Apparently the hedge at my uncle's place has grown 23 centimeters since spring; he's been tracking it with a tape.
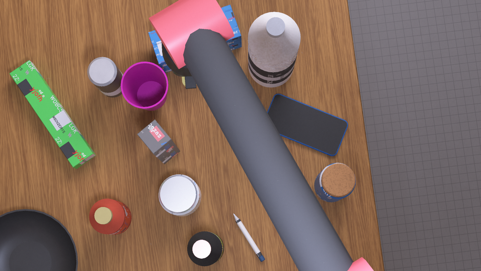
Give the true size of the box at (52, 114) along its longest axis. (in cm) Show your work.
Distance from the camera ≈ 168.9 cm
Edge pixels: (19, 66), (85, 162)
Span in the image = sqrt((85 - 19)^2 + (162 - 66)^2) = 116 px
Focal length ≈ 900 px
Real span = distance from the camera * span in the image / focal length = 168.9 * 116 / 900 = 21.8 cm
